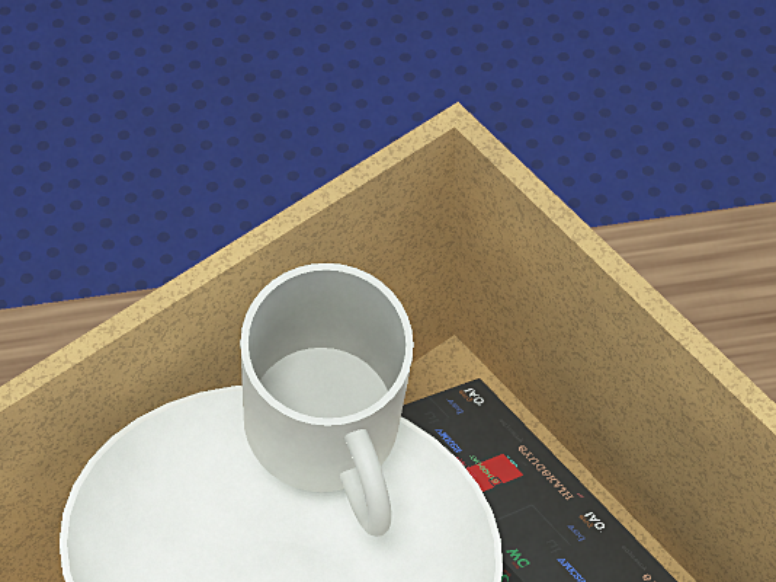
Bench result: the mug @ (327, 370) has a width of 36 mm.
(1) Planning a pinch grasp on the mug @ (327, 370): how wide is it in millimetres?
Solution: 36 mm
